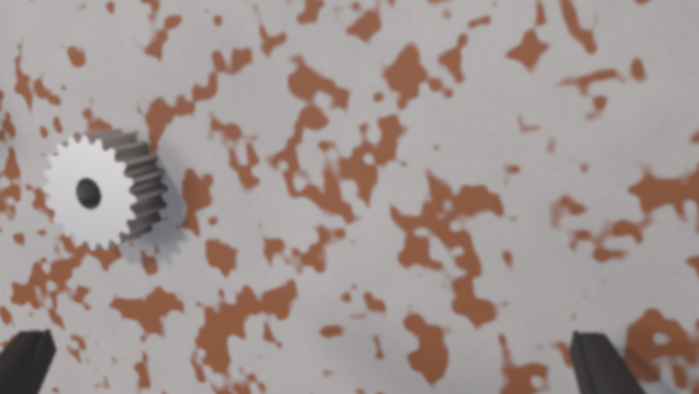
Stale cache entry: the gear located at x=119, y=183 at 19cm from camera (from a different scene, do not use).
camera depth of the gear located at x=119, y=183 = 16cm.
